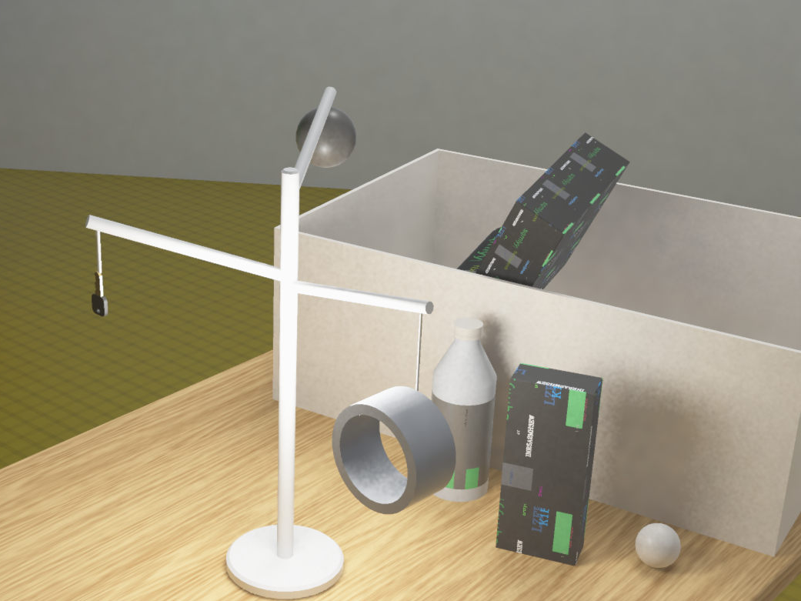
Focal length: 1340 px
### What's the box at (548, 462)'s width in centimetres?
8.4

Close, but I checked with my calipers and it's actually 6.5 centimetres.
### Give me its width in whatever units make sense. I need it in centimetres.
6.5

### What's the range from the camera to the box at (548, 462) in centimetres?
98.1

